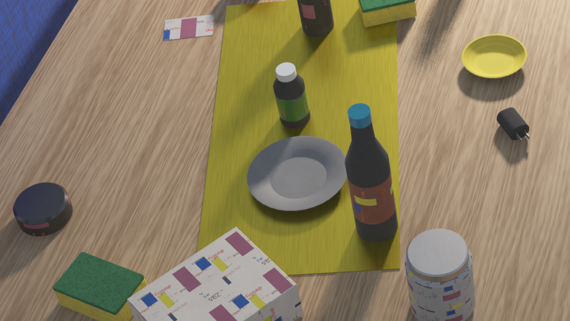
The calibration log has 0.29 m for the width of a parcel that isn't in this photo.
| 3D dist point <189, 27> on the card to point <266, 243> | 0.52 m. |
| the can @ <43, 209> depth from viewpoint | 1.97 m. |
